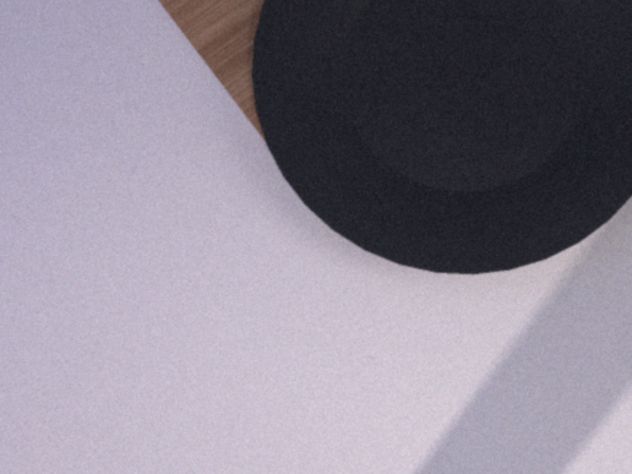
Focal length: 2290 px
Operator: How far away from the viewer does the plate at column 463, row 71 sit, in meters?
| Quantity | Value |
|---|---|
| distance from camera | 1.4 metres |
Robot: 1.4
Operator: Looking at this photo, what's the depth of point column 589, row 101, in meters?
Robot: 1.39
